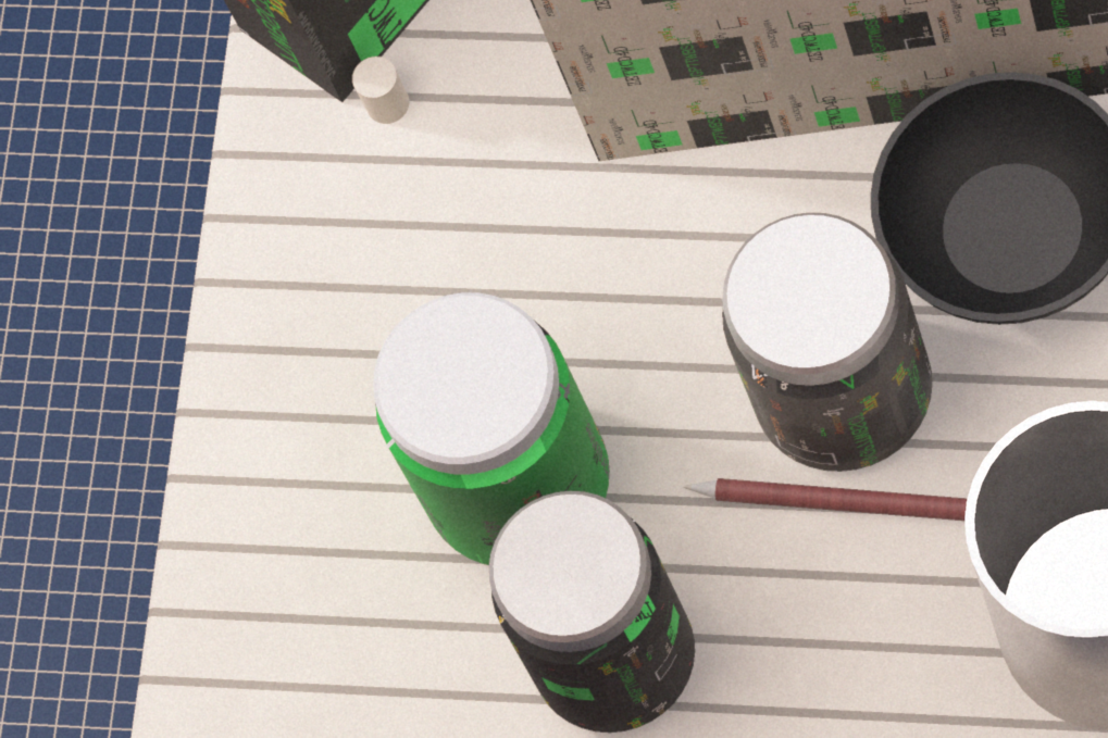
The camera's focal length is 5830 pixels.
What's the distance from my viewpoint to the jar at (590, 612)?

208cm.

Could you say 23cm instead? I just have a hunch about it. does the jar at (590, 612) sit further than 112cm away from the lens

Yes.

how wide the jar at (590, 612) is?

6cm.

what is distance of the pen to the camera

219cm.

